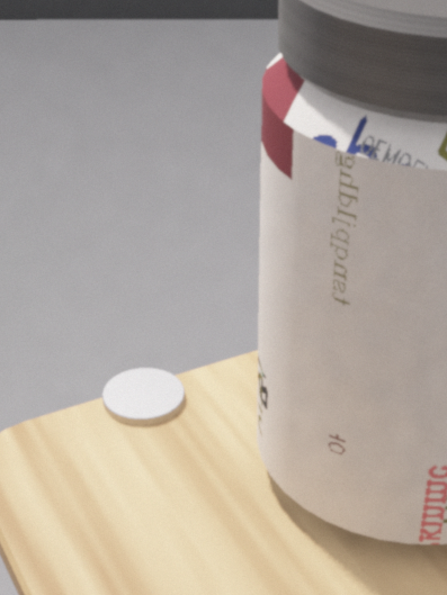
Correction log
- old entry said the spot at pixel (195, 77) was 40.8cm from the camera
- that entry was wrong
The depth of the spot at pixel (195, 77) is 311.3cm.
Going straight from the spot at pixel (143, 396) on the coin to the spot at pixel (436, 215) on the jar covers 9.9cm.
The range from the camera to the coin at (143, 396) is 24.3cm.
